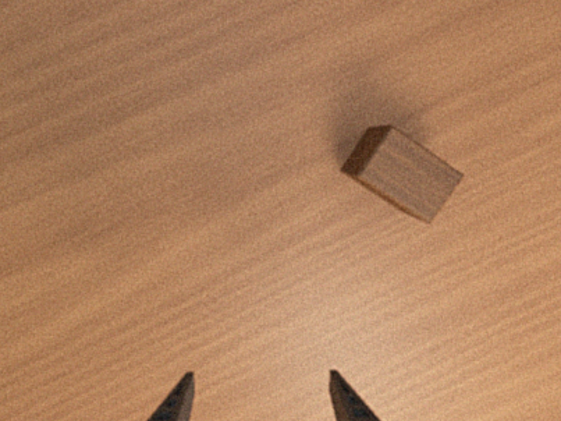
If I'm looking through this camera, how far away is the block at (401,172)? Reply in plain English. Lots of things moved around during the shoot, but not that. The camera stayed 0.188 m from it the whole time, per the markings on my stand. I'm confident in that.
The distance between the lens and the block at (401,172) is 0.188 m.
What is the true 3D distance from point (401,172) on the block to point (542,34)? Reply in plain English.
The Euclidean distance from point (401,172) on the block to point (542,34) measures 0.121 m.
